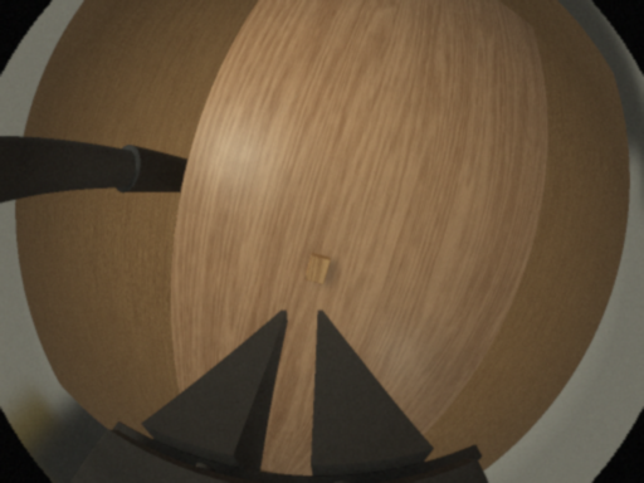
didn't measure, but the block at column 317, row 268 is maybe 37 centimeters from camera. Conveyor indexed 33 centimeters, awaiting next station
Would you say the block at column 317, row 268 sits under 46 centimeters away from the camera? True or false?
true
